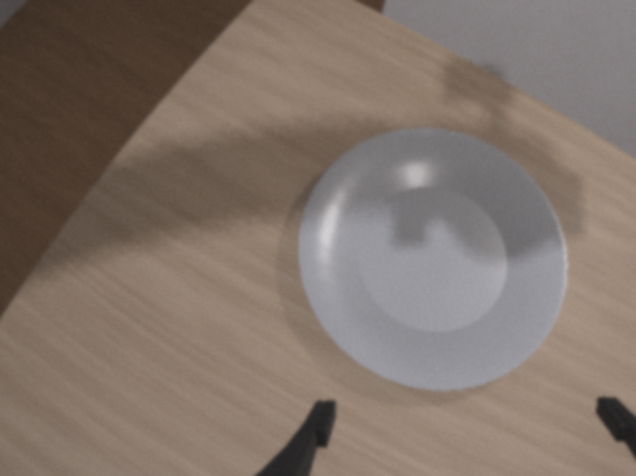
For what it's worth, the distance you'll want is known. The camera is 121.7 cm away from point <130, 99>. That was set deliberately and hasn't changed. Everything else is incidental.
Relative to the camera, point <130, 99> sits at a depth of 121.7 cm.
